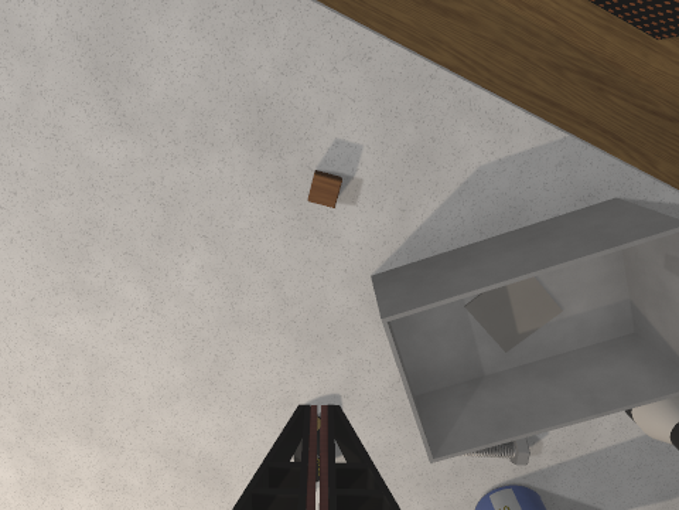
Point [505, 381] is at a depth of 43.3 cm.
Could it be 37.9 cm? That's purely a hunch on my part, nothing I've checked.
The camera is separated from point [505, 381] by 43.3 cm.
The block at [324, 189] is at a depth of 37.1 cm.
